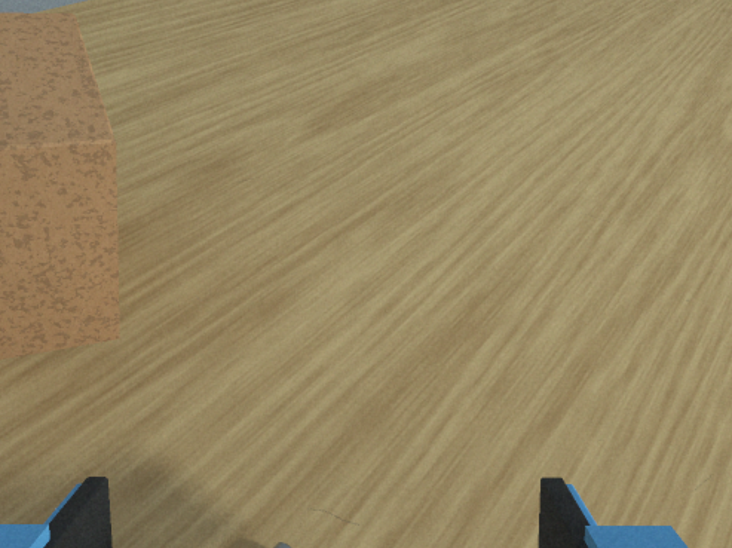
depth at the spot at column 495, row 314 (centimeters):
30.7
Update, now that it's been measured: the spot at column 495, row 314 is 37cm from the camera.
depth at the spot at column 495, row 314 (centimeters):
37
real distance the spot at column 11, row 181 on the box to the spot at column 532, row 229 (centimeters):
29.8
